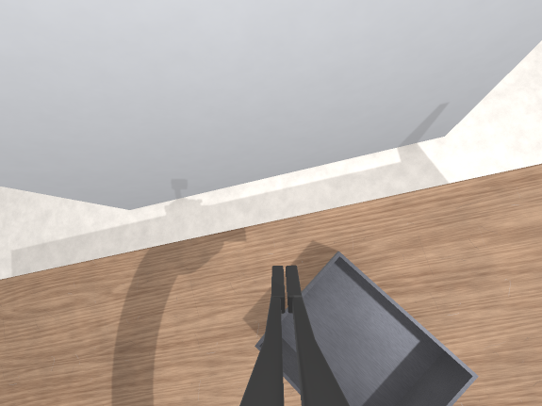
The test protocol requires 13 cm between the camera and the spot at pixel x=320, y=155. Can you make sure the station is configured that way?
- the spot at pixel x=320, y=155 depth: 125 cm
